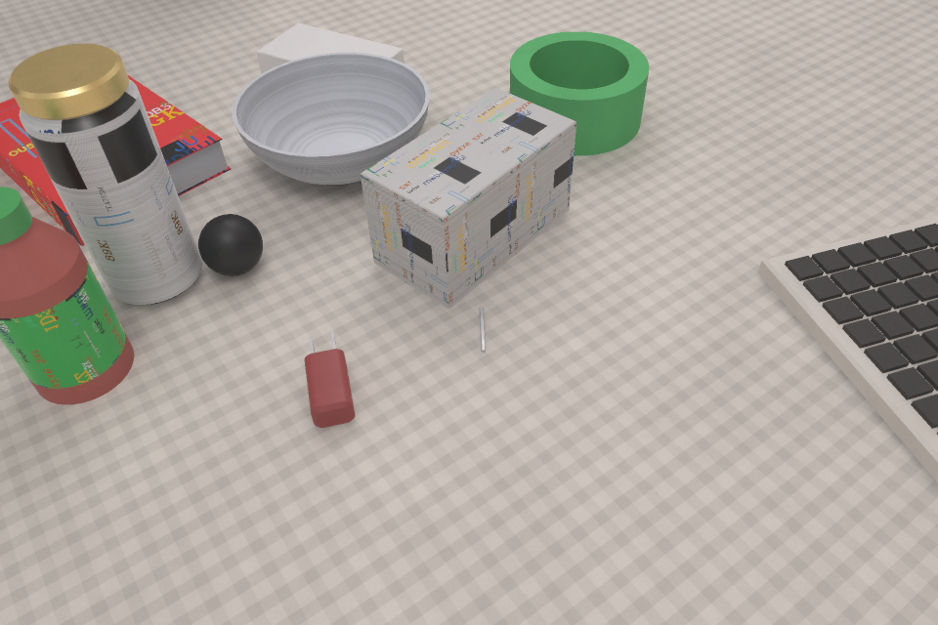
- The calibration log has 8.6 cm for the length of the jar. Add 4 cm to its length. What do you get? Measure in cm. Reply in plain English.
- It works out to 12.6 cm.
